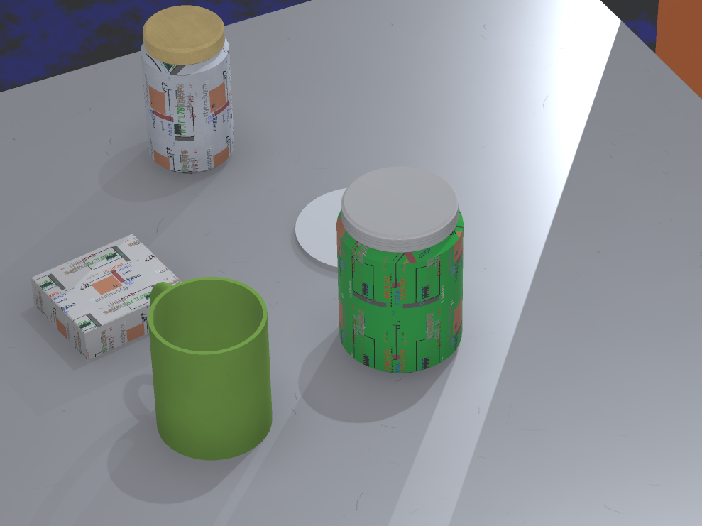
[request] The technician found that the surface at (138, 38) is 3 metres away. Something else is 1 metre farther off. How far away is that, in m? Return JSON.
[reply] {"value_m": 4}
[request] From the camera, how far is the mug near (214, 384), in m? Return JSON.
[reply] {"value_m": 1.52}
